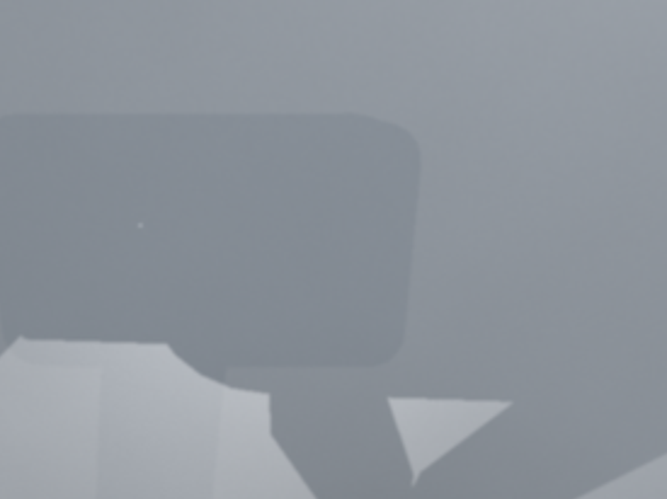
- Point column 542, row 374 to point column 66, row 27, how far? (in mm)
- Around 76 mm
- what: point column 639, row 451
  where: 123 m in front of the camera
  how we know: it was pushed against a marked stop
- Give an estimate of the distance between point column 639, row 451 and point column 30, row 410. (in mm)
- Around 90 mm
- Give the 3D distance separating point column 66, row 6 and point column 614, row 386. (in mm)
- Around 87 mm
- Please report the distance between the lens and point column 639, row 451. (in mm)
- About 123 mm, going by the photo. Is 123 m a typo?
